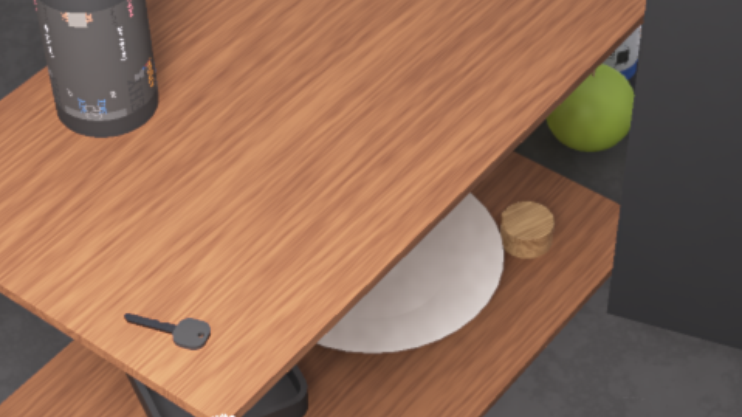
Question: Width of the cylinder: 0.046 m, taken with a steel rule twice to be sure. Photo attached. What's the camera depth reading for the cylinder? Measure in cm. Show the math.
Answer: Real size = 4.6 cm, as given
Edges: (501, 230), (552, 230)
Size in pixels = 552 - 501 = 51 px
Focal length ≈ 1750 px
Depth = focal length * real size / size in pixels = 1750 * 4.6 / 51 = 157.8 cm
